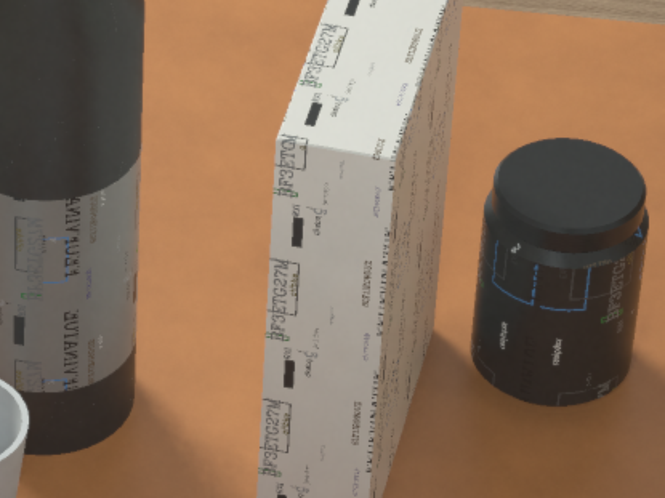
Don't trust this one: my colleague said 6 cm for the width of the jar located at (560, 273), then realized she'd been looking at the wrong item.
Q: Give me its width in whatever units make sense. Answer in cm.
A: Measured across, the jar located at (560, 273) comes to 8 cm.
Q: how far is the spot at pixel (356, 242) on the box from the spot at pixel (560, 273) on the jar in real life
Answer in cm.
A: The direct distance between the spot at pixel (560, 273) on the jar and the spot at pixel (356, 242) on the box works out to 17 cm.
